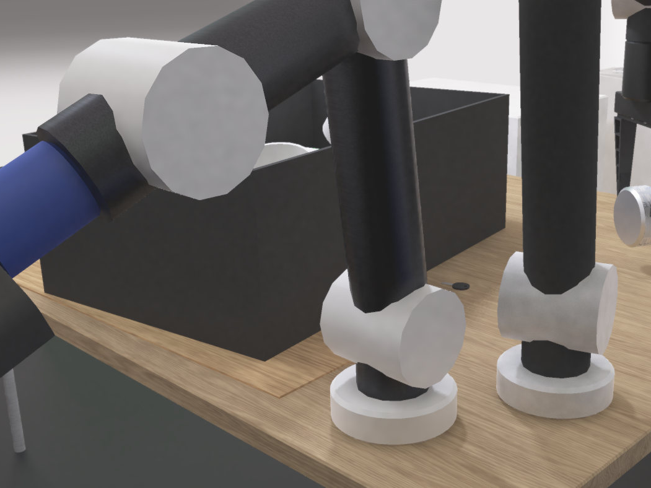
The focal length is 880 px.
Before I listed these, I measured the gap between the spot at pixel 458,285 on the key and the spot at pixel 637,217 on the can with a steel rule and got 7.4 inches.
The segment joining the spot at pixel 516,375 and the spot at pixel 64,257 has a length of 17.7 inches.
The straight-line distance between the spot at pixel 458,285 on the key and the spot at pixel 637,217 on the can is 7.4 inches.
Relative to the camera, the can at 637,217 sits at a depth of 33.6 inches.
